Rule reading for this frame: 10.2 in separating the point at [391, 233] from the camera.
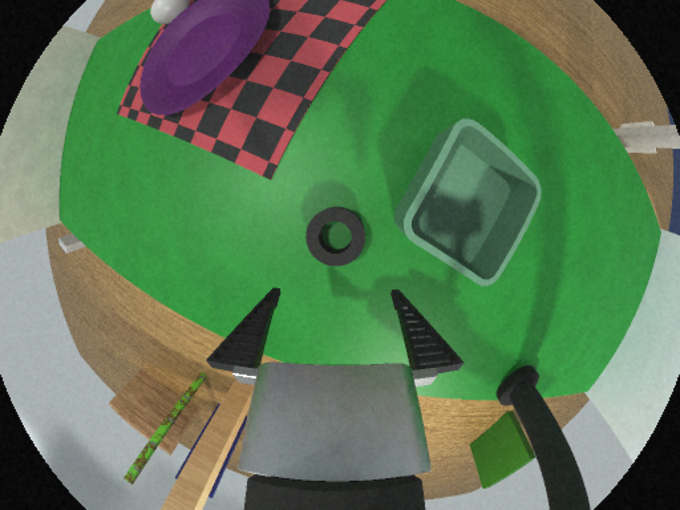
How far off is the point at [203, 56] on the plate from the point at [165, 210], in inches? 9.9
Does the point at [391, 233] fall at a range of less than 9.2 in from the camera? no
